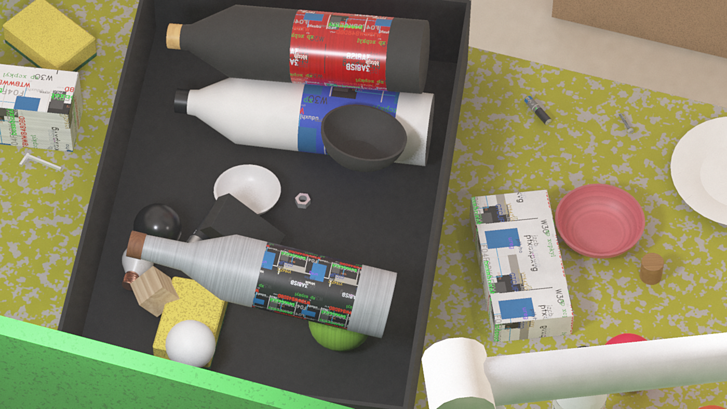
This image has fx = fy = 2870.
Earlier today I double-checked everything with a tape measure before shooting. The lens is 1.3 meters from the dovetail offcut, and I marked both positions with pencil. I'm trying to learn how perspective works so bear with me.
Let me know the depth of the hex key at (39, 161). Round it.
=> 3.5 meters.
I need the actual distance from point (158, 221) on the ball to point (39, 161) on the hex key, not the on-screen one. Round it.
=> 0.2 meters.
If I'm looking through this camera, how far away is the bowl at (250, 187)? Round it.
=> 3.5 meters.
